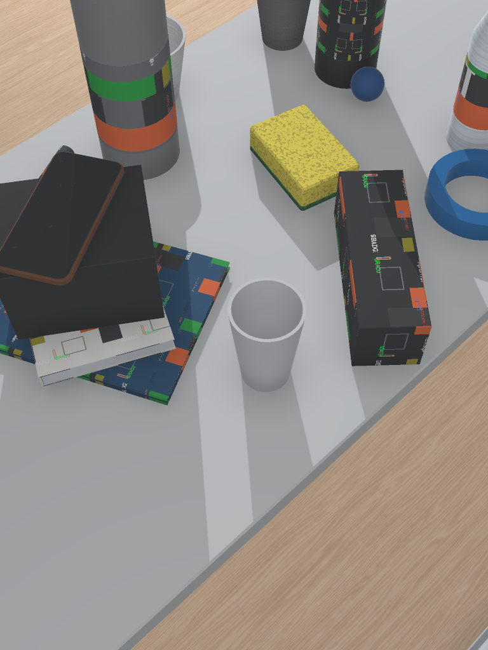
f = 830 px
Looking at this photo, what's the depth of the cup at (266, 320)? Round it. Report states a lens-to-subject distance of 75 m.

It looks closer to 75 cm, so I'd double-check that 75 m.

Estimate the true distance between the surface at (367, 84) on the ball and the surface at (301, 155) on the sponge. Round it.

about 14 cm

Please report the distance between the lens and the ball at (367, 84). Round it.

about 96 cm

